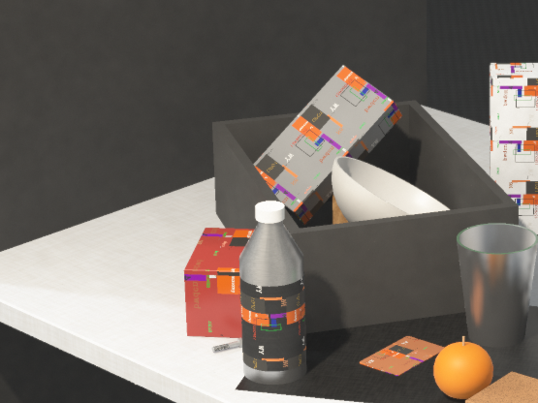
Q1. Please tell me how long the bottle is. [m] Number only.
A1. 0.19

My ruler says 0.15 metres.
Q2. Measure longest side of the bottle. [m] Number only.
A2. 0.15

